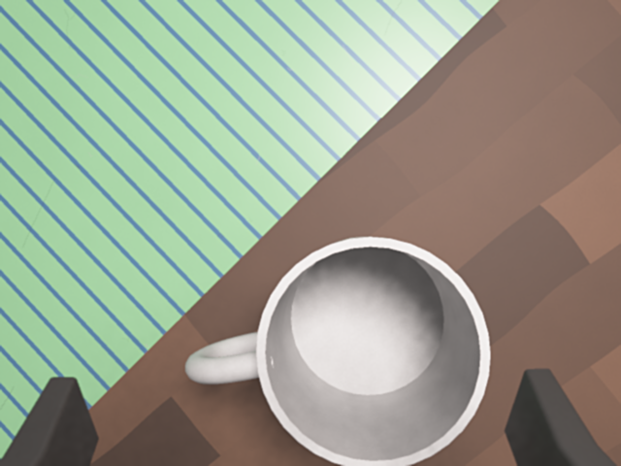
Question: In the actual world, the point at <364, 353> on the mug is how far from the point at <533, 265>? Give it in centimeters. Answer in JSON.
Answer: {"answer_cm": 9.2}

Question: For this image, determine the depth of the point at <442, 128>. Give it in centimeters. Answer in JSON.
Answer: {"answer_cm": 26.4}

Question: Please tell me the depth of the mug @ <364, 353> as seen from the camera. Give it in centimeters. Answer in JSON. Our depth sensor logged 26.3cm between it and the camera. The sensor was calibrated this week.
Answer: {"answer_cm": 26.3}

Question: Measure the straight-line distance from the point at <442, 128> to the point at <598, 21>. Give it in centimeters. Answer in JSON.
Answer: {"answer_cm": 8.8}

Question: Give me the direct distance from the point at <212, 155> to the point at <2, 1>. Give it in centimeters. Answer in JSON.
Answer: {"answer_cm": 13.8}

